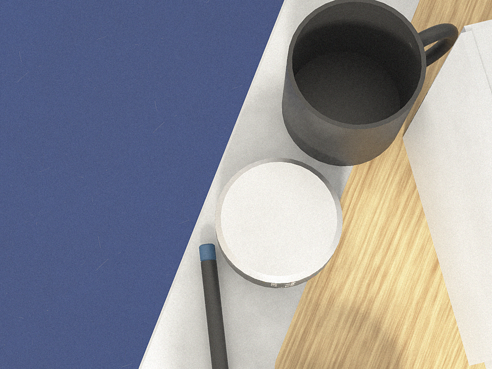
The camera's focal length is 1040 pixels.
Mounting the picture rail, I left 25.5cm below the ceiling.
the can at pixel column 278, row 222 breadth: 8.4cm
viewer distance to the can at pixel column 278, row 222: 69cm
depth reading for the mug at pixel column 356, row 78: 74.4cm
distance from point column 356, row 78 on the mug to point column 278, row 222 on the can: 12.8cm
